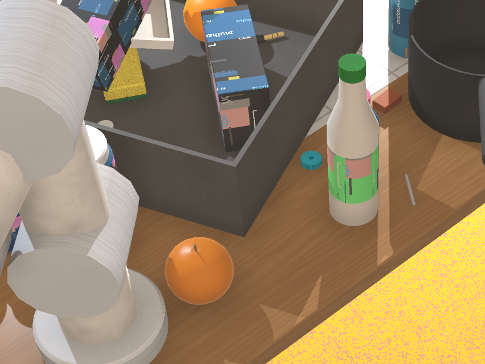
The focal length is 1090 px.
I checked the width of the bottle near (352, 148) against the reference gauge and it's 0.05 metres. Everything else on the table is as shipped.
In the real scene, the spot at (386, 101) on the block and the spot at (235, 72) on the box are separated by 0.19 metres, point to point.
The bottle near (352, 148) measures 0.05 metres across.
